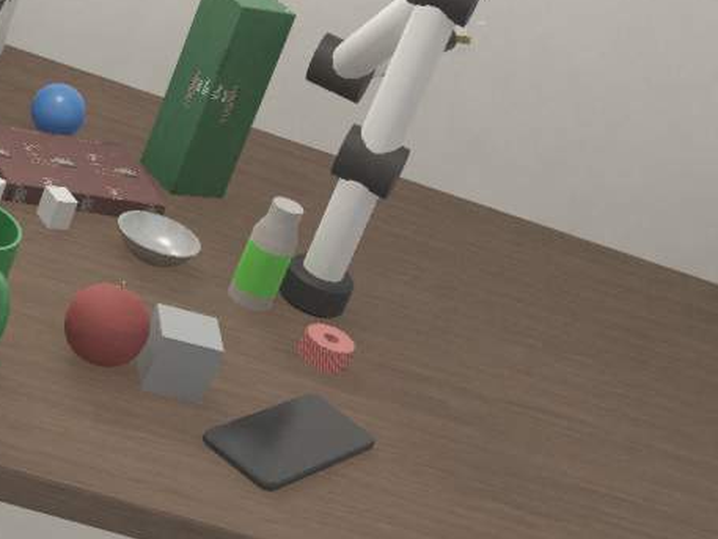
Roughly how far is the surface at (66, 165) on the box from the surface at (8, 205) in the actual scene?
About 0.1 m.
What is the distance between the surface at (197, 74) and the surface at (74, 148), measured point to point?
About 0.14 m.
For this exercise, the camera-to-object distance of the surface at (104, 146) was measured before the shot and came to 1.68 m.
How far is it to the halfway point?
0.84 m.
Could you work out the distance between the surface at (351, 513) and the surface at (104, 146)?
About 0.56 m.
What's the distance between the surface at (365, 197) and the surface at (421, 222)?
About 0.37 m.
